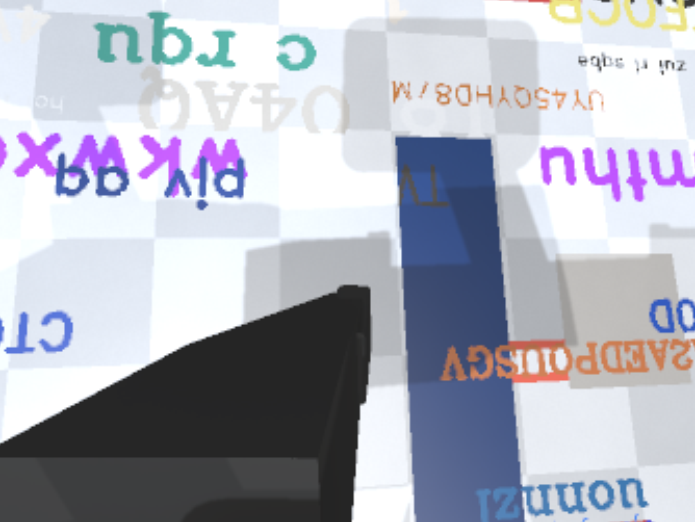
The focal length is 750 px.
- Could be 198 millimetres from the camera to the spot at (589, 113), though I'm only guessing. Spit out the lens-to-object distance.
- Along the camera's viewing axis, the spot at (589, 113) is 230 millimetres out.
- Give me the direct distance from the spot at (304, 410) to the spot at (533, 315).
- The distance from the spot at (304, 410) to the spot at (533, 315) is 146 millimetres.
